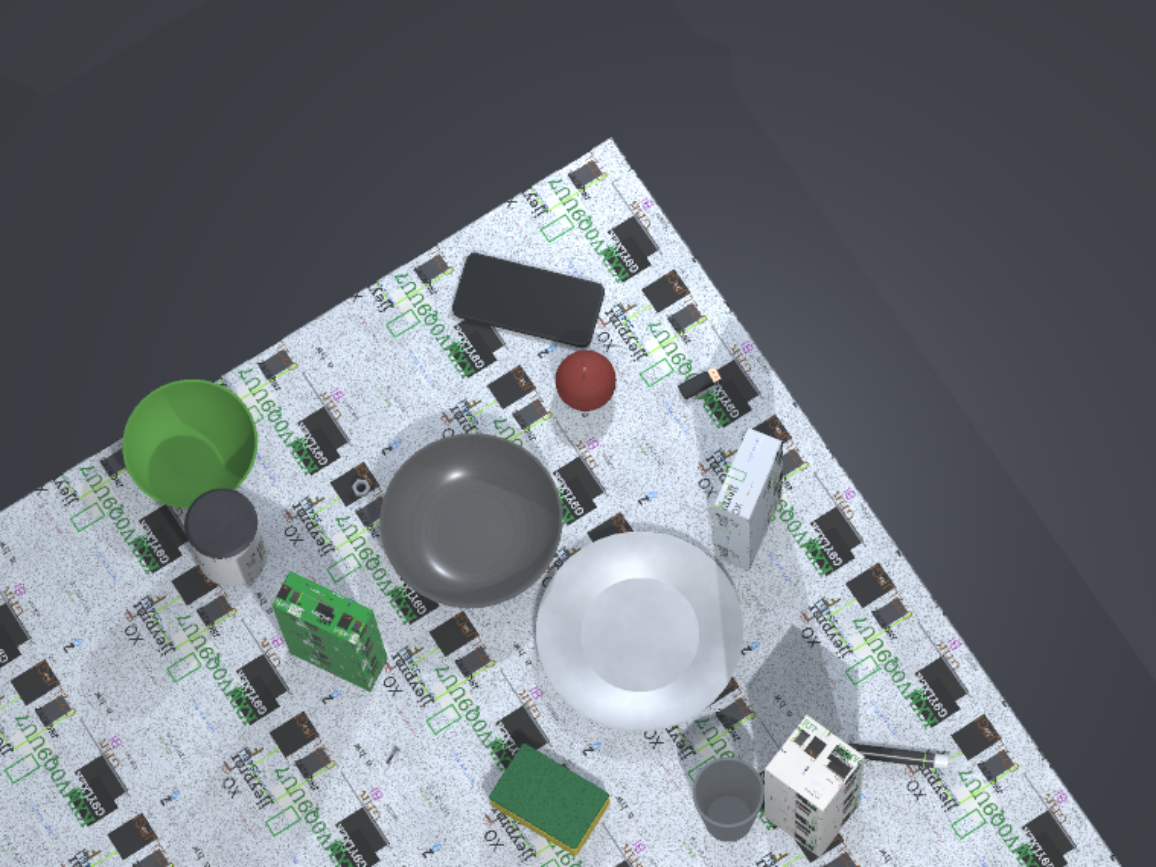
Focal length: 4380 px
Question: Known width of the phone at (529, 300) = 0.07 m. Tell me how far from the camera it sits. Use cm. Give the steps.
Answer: Actual span = 7.0 cm (from the question)
Endpoints: (520, 333), (536, 269)
Apparent span = sqrt((536 - 520)^2 + (333 - 269)^2) = 66 px
Distance = focal length * actual span / apparent span = 4380 * 7.0 / 66 = 464.5 cm
